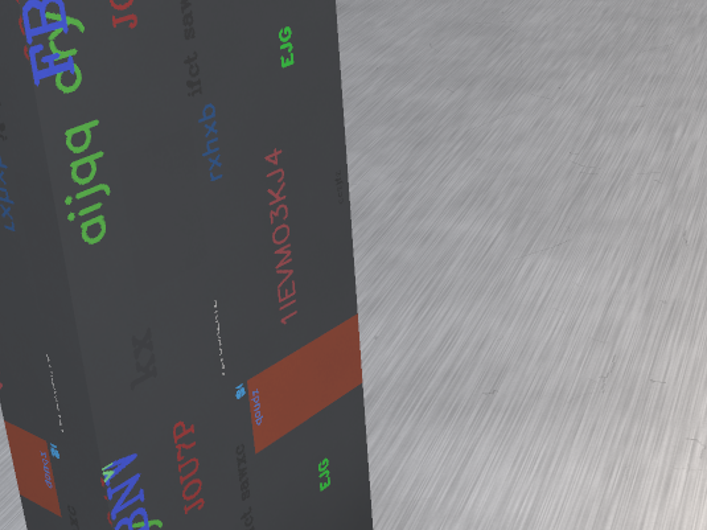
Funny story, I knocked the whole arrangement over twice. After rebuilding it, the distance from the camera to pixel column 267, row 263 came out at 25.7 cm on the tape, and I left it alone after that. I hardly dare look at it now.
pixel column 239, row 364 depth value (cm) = 25.7
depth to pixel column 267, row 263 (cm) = 25.7
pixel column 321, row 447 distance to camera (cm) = 28.6
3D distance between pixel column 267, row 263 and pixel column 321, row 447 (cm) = 5.2
